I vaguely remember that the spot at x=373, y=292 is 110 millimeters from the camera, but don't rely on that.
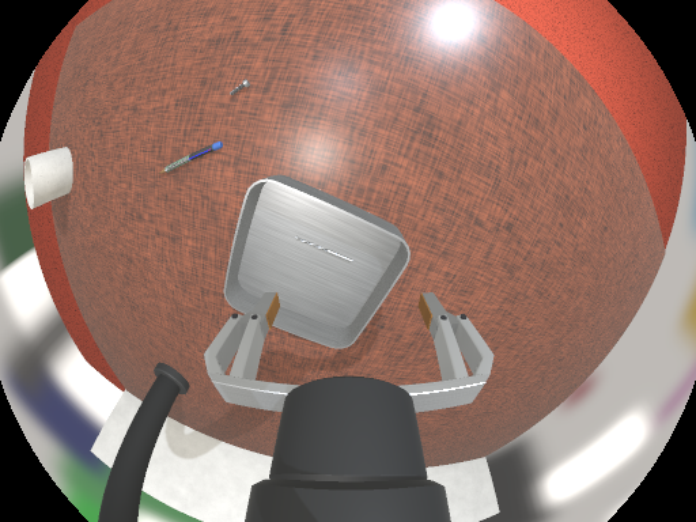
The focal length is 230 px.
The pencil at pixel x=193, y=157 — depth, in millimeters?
168
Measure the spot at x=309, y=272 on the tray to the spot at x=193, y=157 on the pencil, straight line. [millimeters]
165
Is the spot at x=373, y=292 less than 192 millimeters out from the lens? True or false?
false
